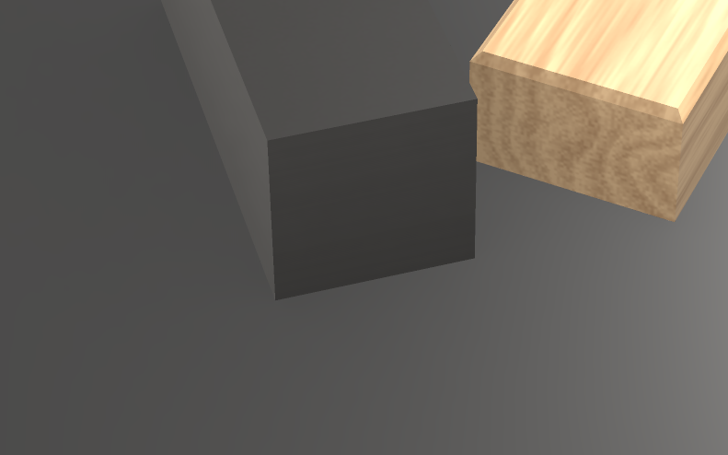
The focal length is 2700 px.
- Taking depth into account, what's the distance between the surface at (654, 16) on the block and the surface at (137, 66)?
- 8.7 centimeters
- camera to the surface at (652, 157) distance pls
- 40.7 centimeters
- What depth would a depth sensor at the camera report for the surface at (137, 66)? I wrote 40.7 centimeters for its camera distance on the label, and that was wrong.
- 44.5 centimeters
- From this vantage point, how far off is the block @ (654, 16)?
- 41.6 centimeters
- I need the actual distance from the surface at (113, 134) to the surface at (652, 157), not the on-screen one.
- 8.8 centimeters
